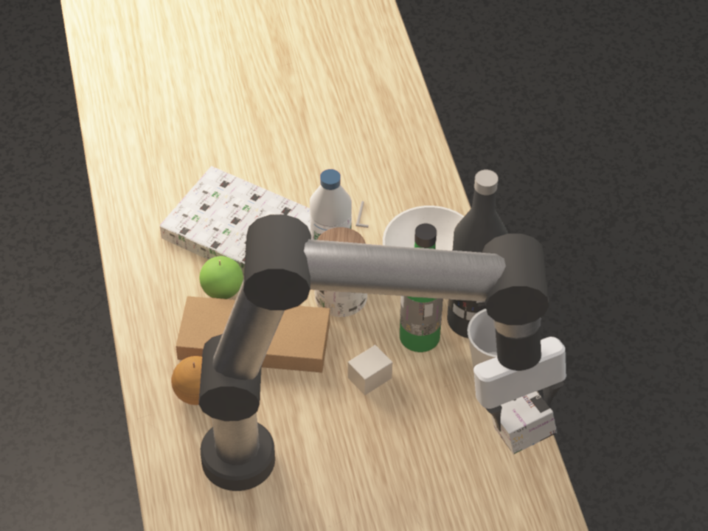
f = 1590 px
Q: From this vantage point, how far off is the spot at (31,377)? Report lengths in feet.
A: ~11ft
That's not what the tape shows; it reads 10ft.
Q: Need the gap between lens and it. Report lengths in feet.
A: 10ft
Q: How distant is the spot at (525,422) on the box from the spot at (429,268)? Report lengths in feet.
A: ~1ft
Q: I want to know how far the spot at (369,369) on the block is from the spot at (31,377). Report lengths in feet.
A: ~4ft
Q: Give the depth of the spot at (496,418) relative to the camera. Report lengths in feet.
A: ~6ft
